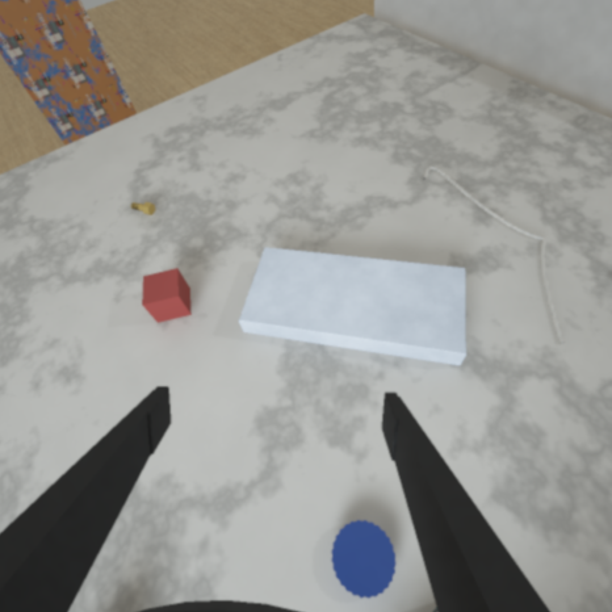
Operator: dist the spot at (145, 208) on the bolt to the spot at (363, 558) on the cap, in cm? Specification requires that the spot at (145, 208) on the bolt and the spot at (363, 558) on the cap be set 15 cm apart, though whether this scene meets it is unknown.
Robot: 46.1 cm
